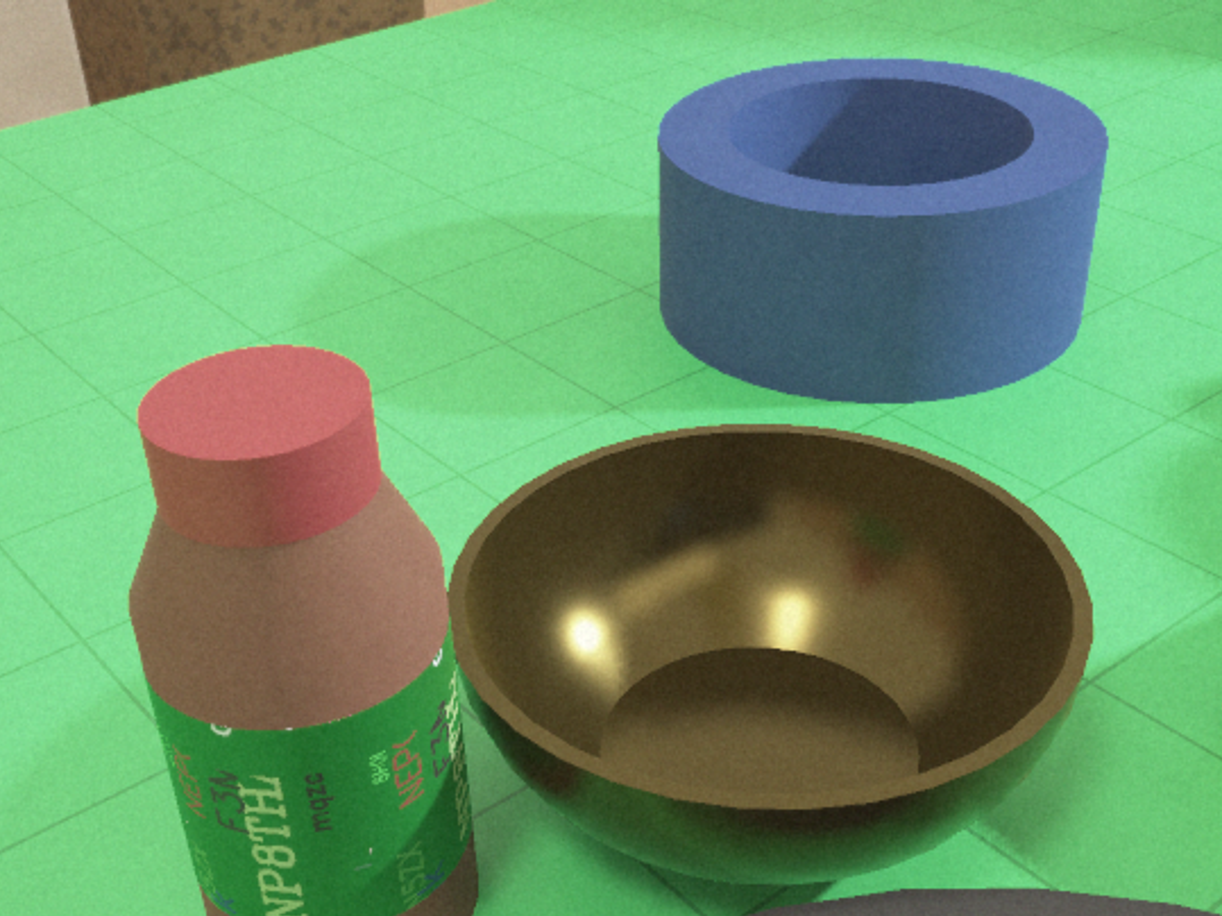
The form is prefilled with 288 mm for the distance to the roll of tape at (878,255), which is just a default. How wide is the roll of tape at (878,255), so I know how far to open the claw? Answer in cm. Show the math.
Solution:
Distance ≈ 38.7 cm
Edges: (660, 230), (1093, 230)
Apparent span = 1093 − 660 = 433 px
Focal length ≈ 1580 px
Real span = distance × apparent span ÷ focal length = 38.7 × 433 ÷ 1580 = 10.6 cm
